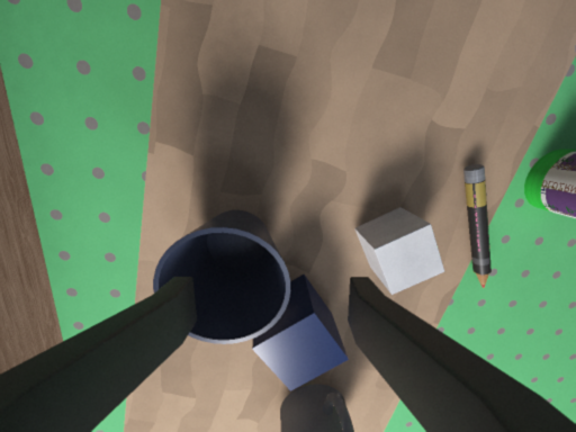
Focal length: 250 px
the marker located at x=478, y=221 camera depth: 0.222m.
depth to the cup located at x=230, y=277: 0.217m.
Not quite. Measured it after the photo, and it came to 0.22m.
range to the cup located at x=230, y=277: 0.22m.
